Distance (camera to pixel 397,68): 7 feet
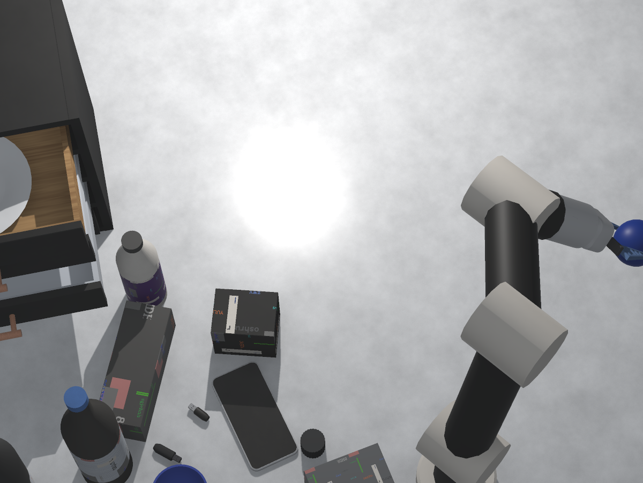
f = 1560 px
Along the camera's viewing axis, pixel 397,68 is 7 feet out.
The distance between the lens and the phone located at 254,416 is 6 feet.
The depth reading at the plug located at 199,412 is 6 feet.
